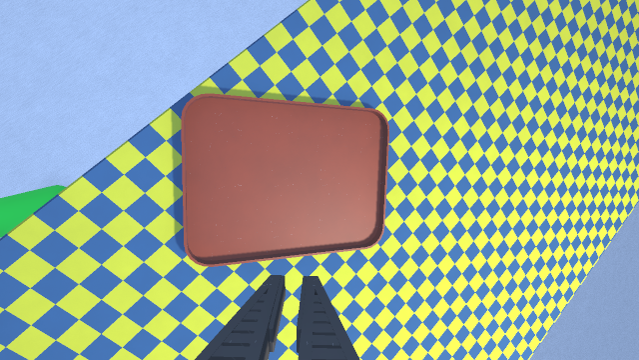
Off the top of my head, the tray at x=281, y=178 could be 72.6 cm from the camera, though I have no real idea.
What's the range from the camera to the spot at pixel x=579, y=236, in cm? ~61.9 cm.
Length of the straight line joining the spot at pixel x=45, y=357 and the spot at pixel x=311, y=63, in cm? ~43.8 cm.
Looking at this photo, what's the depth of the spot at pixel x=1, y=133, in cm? ~88 cm.
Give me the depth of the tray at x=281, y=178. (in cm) ~35.9 cm.
